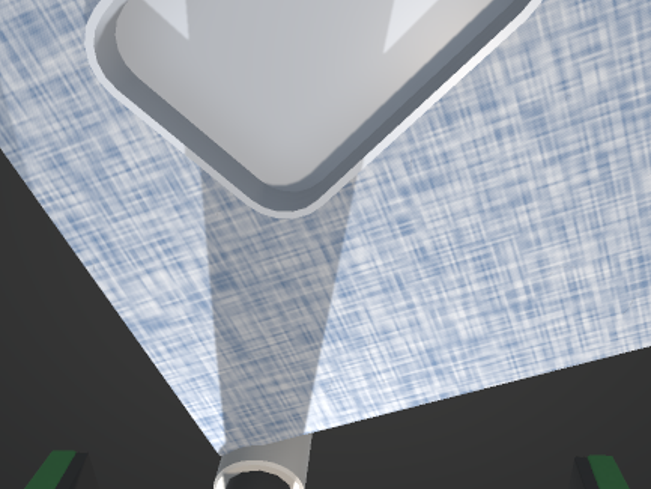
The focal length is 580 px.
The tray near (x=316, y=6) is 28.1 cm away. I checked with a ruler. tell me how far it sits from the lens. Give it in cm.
28.1
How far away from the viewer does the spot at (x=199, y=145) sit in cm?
31.1
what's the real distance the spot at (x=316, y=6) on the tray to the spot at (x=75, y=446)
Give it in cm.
132.7
